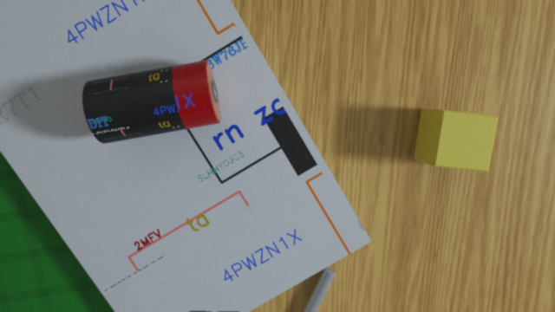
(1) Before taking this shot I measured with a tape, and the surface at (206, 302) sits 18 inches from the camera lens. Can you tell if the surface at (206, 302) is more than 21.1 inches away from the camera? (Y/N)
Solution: N
